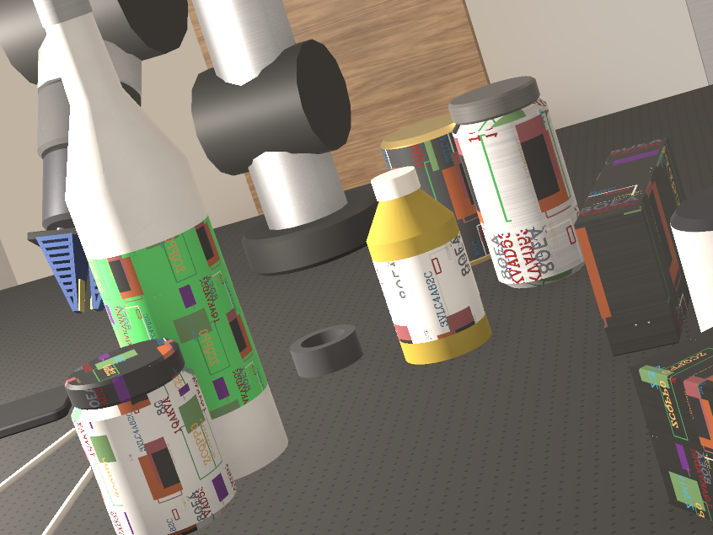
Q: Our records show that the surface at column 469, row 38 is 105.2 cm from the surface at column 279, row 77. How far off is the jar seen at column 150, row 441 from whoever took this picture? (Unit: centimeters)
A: Around 89.1 cm.
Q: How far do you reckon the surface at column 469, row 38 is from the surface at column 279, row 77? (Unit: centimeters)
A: 105.2 cm.
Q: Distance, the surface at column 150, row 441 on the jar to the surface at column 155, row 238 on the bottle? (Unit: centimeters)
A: Around 12.1 cm.
